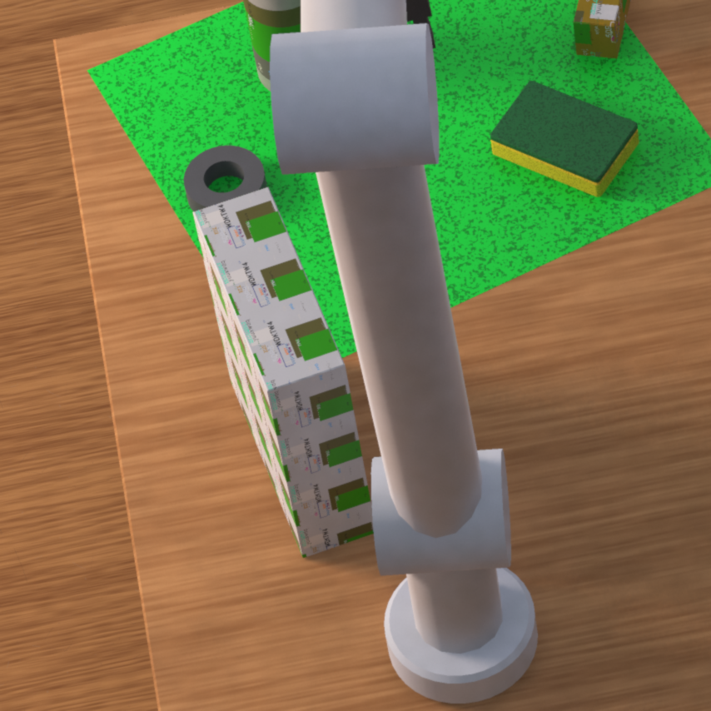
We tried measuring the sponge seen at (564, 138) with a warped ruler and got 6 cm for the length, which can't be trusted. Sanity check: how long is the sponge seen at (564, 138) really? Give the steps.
Distance from the camera ≈ 337.2 cm
Edges: (505, 114), (624, 162)
Apparent size = √((624 - 505)² + (162 - 114)²) = 128 px
Focal length ≈ 4320 px
True size = distance from the camera · apparent size / focal length = 337.2 · 128 / 4320 = 10.0 cm
